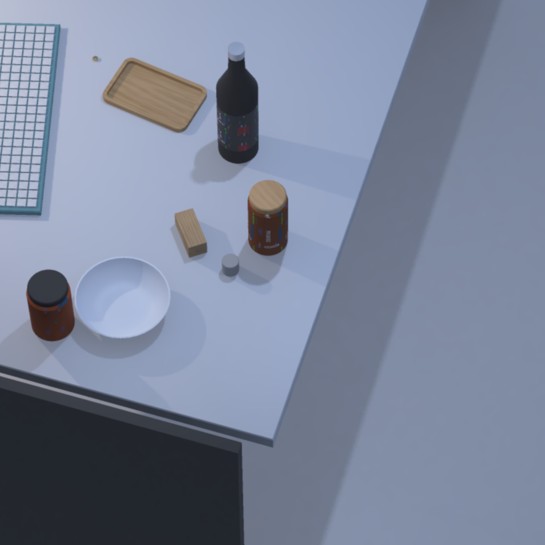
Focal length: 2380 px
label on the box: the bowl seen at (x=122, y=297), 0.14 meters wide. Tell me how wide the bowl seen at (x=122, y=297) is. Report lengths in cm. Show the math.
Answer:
Real size = 14.0 cm, as given
There's nothing to calculate: the width is 14.0 cm.
